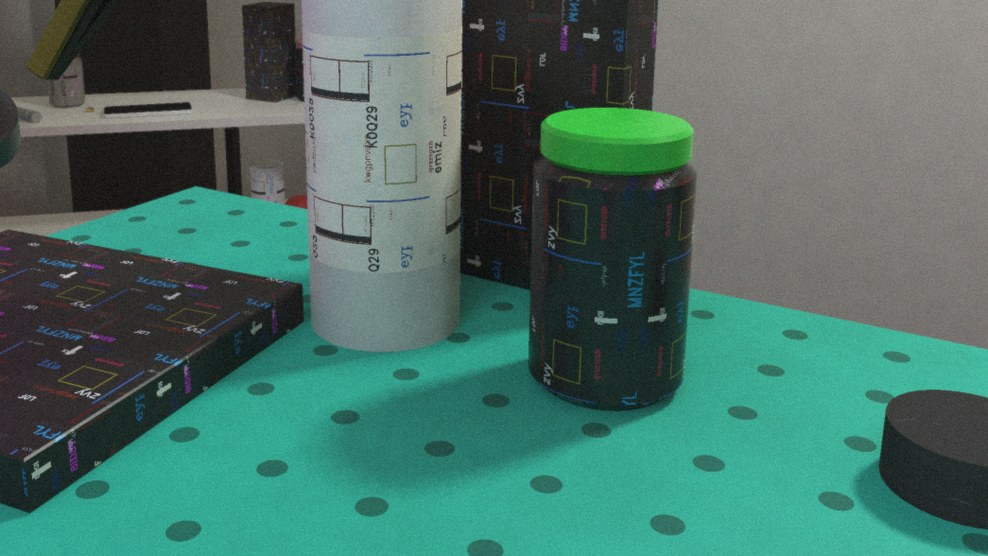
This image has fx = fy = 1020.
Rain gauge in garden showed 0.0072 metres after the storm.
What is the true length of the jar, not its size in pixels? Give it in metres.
The longest visible dimension of the jar is 0.127 metres.

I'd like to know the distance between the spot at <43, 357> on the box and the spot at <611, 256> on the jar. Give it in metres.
As the crow flies, the spot at <43, 357> on the box to the spot at <611, 256> on the jar is 0.241 metres.

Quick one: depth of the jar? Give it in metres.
Seen from the camera, the jar lies at a depth of 0.405 metres.

